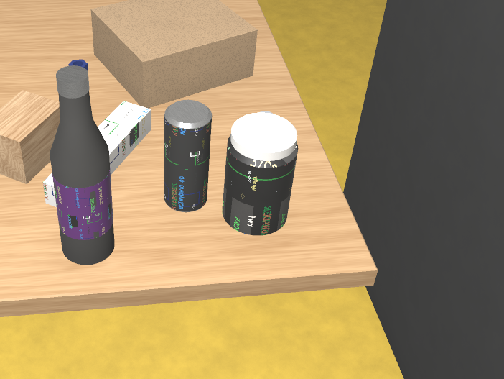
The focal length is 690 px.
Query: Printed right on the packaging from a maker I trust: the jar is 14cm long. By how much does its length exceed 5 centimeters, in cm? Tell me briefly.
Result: It works out to 9 centimeters.
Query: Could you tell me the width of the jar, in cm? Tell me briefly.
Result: The true width of the jar is 7.3 centimeters.
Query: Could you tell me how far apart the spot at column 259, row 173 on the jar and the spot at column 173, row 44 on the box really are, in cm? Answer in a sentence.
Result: Measured in 3D, the distance from the spot at column 259, row 173 on the jar to the spot at column 173, row 44 on the box is 31.3 centimeters.
